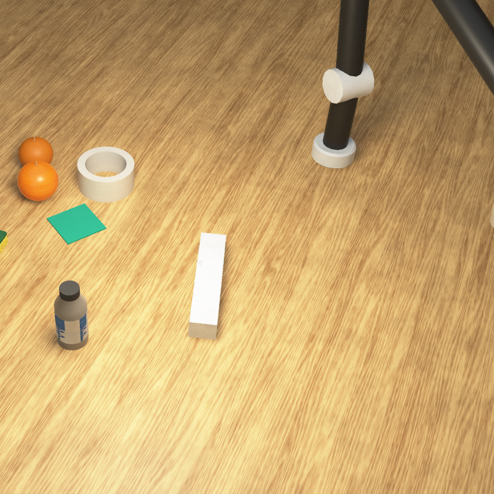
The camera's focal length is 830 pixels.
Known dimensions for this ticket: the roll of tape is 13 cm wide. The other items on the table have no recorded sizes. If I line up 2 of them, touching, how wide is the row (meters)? 0.26 meters
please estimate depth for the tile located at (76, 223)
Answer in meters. About 1.9 meters
